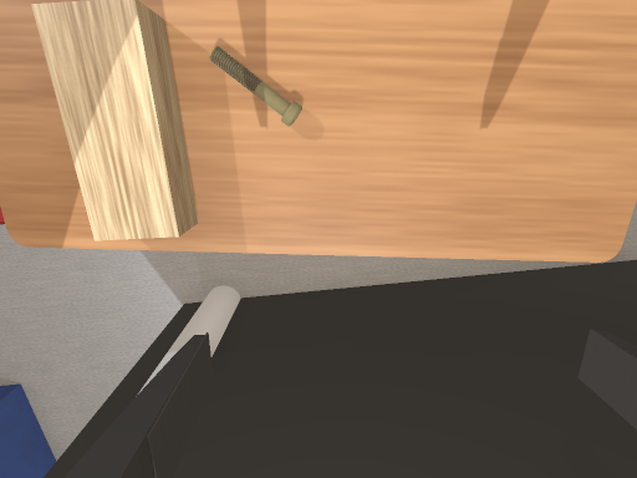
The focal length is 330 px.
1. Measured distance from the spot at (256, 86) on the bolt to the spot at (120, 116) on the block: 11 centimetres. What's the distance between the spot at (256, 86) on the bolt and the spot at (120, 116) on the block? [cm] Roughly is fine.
I'll go with the given 11 centimetres.
